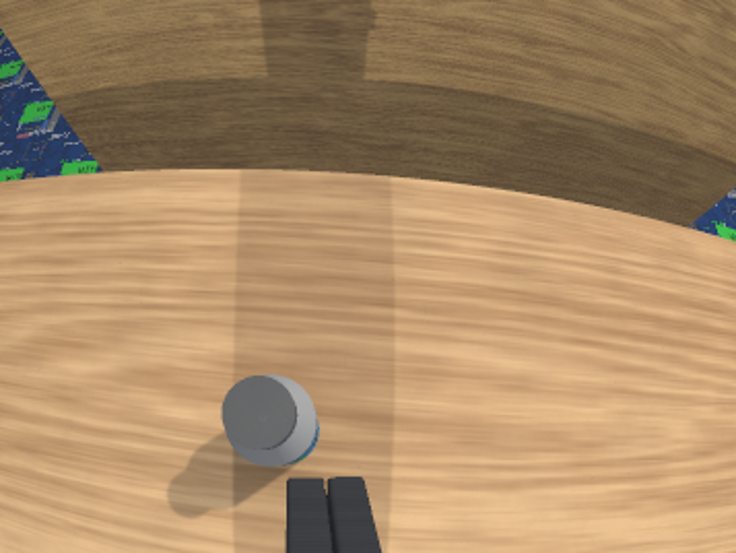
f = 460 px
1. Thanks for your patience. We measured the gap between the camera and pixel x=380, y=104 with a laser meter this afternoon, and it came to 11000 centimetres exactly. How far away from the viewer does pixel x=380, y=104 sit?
Roughly 69.7 centimetres. The 11000 centimetres figure must have the wrong number or unit.
